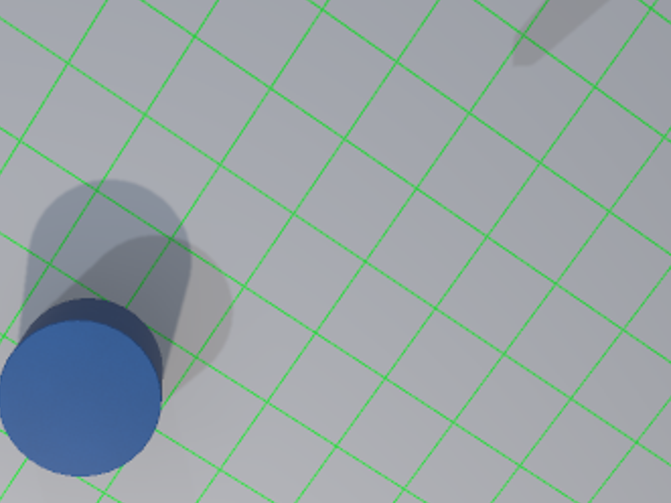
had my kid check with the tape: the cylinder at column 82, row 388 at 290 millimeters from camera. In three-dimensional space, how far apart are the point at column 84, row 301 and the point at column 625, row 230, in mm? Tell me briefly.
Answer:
Straight line: 194 millimeters.
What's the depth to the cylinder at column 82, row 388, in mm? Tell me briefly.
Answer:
From what you told me, 290 millimeters.
